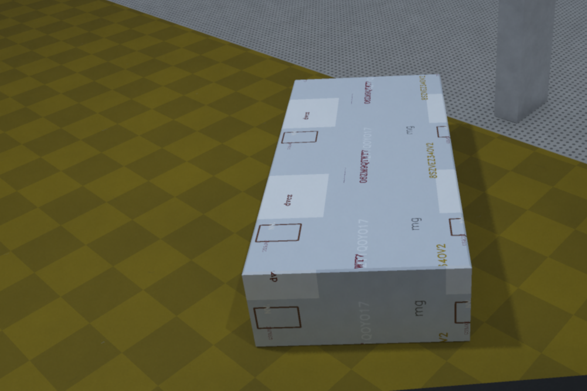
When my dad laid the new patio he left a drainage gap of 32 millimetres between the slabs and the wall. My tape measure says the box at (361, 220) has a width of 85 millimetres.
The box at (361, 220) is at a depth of 279 millimetres.
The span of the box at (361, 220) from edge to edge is 85 millimetres.
